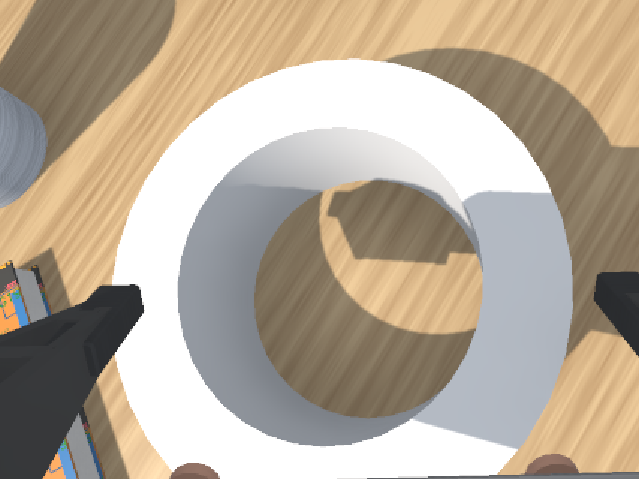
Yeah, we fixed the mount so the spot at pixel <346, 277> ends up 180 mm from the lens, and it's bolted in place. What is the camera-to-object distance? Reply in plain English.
It's 180 mm away.

